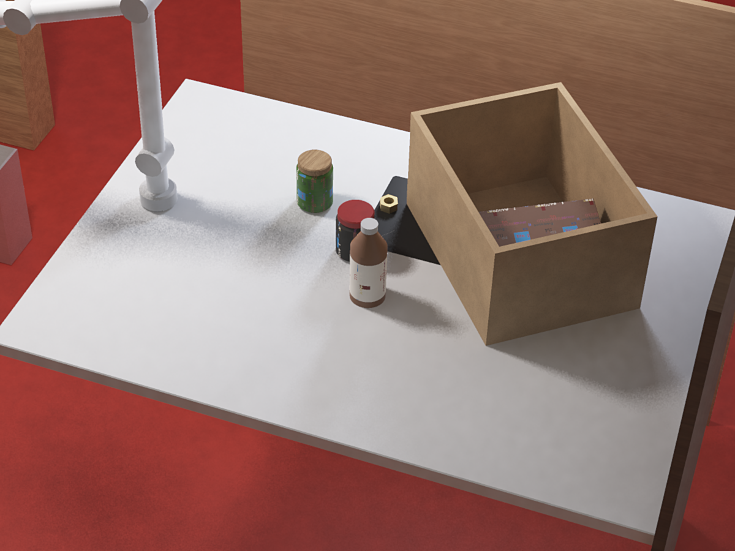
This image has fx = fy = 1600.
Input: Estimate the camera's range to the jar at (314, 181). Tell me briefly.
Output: About 2.99 metres from the camera.
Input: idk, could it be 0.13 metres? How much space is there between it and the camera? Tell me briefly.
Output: It's about 2.99 metres away.
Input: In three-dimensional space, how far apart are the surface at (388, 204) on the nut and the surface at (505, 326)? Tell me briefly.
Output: roughly 0.4 metres
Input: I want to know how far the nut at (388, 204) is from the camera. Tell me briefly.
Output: I'd estimate 3.05 metres.
